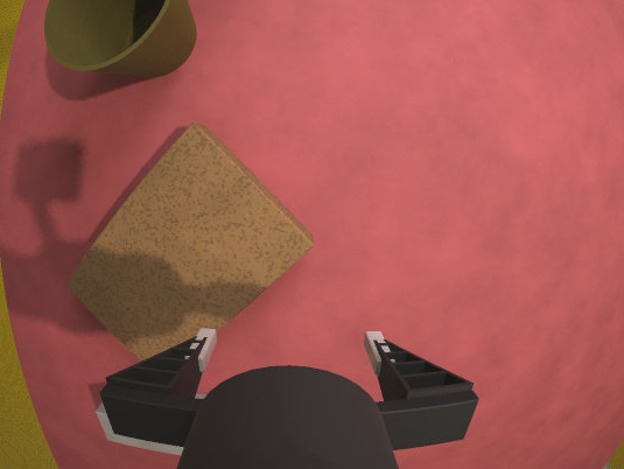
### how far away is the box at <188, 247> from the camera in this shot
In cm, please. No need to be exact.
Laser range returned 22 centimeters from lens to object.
22 centimeters

